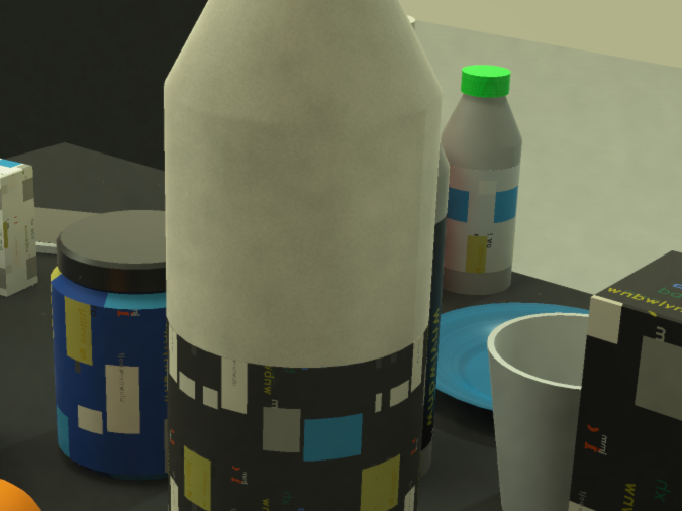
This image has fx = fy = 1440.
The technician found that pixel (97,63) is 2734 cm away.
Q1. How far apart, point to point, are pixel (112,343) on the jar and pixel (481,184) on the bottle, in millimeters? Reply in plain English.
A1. ~315 millimeters

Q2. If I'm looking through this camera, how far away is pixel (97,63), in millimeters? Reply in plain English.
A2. That 2734 cm doesn't fit this picture. I'd estimate 2734 millimeters.

